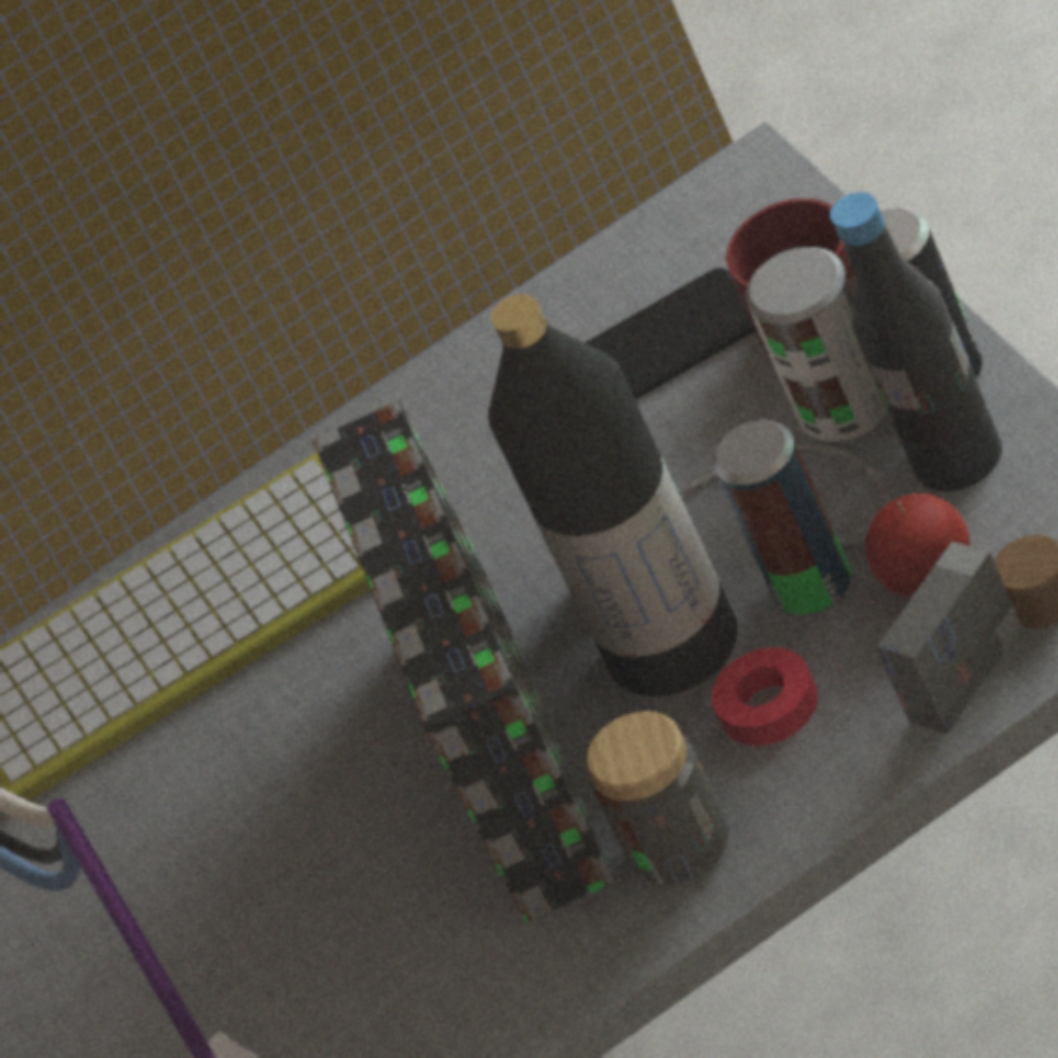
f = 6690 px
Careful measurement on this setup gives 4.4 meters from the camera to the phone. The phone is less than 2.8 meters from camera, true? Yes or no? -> no
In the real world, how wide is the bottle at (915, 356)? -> roughly 0.06 meters
